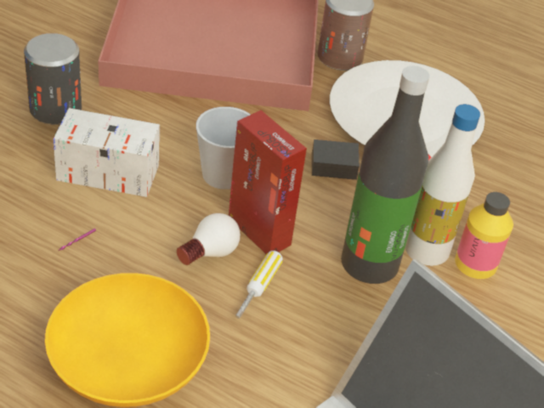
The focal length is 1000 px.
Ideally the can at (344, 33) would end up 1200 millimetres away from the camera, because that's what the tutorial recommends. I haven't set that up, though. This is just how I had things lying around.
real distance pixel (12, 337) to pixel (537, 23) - 1060 millimetres
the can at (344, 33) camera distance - 1527 millimetres
